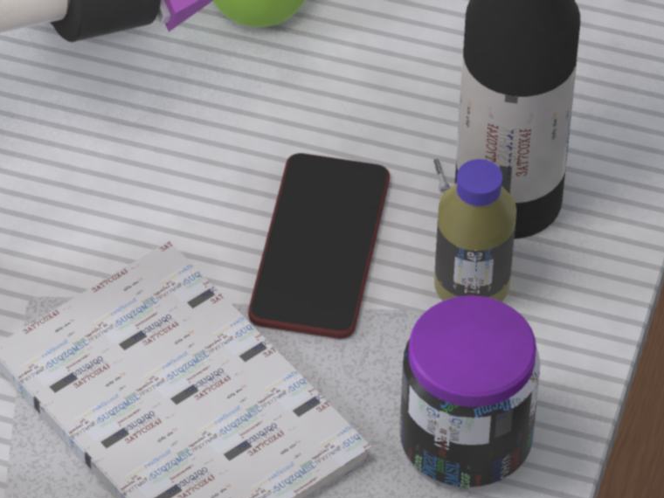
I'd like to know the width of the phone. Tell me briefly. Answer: roughly 7 centimetres
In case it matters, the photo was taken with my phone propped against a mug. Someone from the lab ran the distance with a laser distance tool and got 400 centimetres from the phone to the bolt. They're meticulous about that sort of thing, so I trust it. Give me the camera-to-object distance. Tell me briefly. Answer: 400 centimetres.
